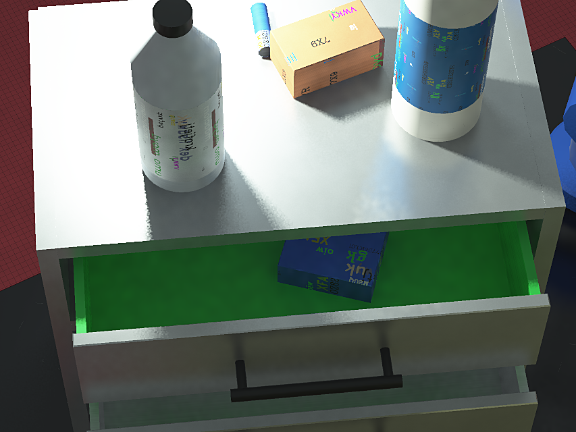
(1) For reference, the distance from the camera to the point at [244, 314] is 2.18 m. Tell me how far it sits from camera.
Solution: 2.18 m
